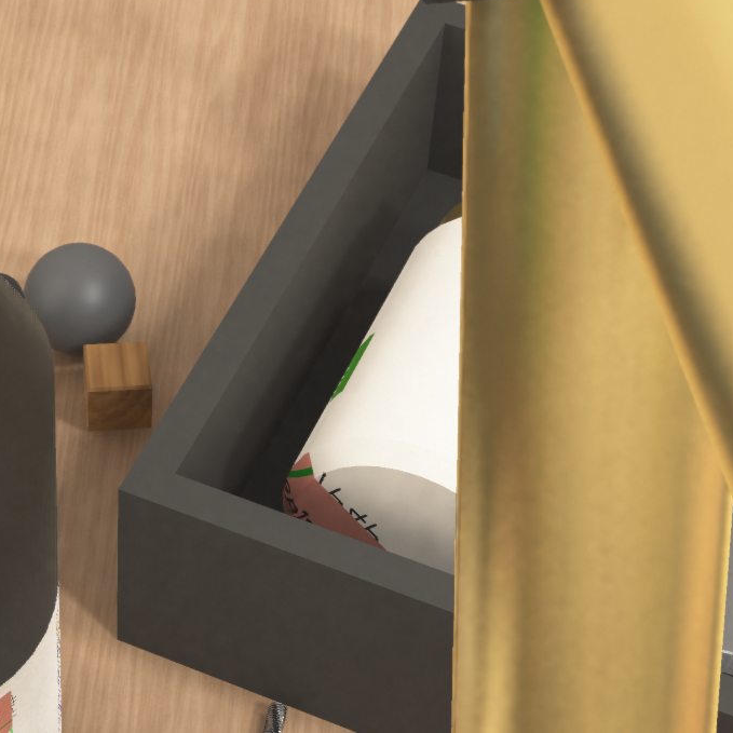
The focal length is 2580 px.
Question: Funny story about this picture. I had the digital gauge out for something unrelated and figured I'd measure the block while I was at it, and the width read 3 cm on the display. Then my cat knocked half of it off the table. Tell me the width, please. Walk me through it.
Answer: Real size = 3.0 cm (given)
So the width is 3.0 cm.
